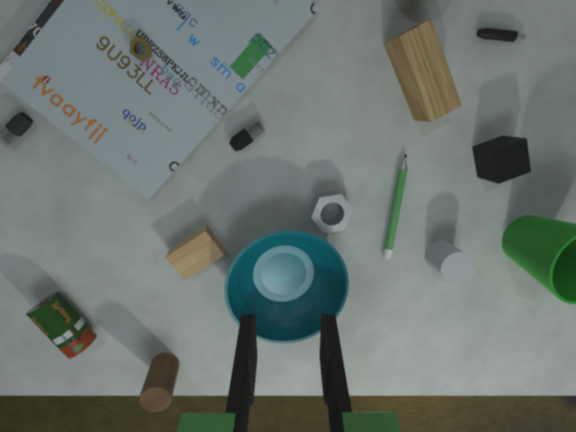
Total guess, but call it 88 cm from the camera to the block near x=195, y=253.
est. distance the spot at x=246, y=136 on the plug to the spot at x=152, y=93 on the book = 9.1 cm.
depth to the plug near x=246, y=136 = 35 cm.
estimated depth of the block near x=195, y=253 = 36.9 cm.
